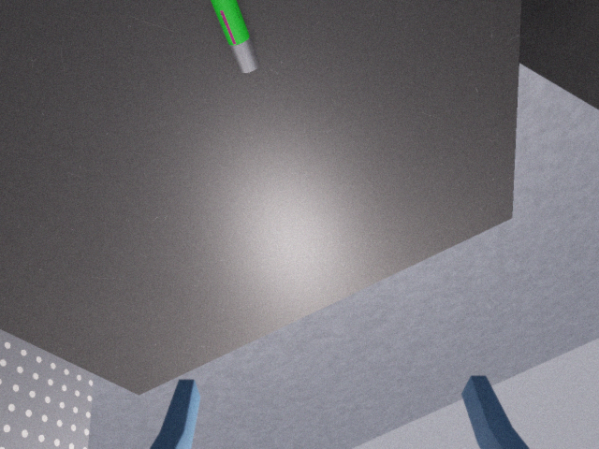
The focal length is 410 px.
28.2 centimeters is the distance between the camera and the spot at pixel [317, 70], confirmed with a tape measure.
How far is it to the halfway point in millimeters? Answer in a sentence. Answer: That would be 141 millimeters.
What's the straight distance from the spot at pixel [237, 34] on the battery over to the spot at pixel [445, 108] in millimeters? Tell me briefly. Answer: 186 millimeters
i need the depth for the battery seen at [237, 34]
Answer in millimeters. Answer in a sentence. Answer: It's 238 millimeters away.
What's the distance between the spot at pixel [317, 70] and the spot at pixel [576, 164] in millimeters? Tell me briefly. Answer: Straight line: 1620 millimeters.
